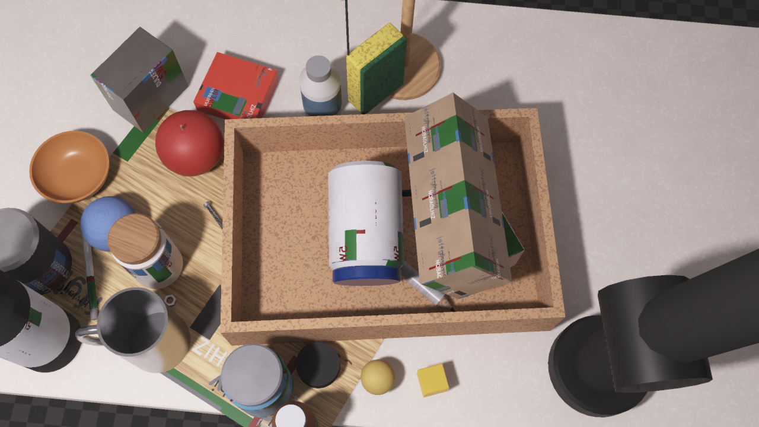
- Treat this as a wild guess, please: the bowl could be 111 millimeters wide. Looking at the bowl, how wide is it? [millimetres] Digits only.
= 95
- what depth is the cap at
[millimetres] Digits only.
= 888
